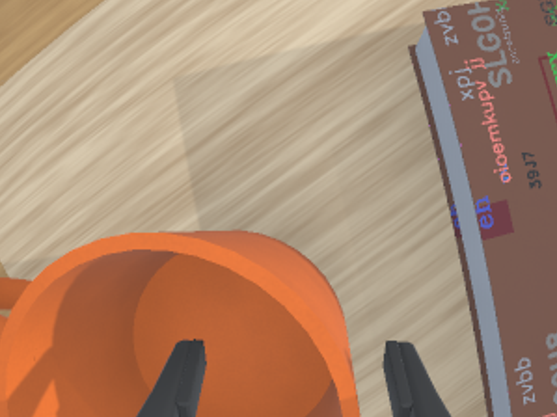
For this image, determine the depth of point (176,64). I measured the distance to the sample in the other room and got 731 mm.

around 169 mm

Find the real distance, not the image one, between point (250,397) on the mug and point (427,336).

around 60 mm

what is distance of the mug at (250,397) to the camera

around 159 mm

